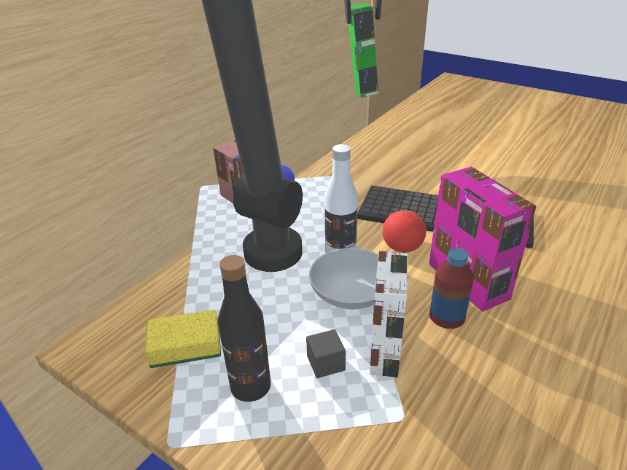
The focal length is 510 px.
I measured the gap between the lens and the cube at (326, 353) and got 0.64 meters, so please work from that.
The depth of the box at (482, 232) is 0.699 meters.
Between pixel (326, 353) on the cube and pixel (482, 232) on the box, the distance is 0.27 meters.
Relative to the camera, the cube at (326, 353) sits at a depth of 0.64 meters.
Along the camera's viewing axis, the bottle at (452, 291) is 0.684 meters out.
